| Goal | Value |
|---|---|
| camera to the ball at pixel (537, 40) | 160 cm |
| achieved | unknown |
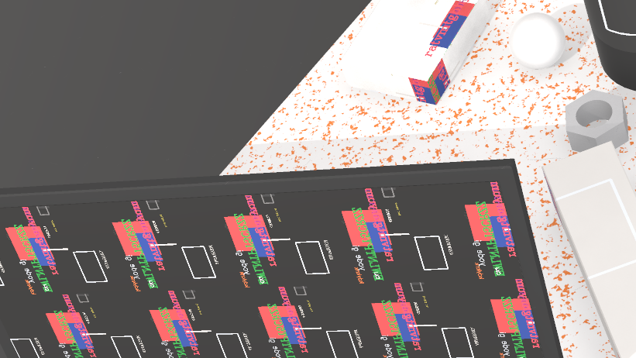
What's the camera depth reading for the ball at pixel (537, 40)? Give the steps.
Actual size ≈ 3.9 cm
Edge pixels: (508, 41), (565, 41)
Apparent size = 565 - 508 = 57 px
Focal length ≈ 1940 px
Depth = focal length · actual size / apparent size = 1940 · 3.9 / 57 = 132.7 cm
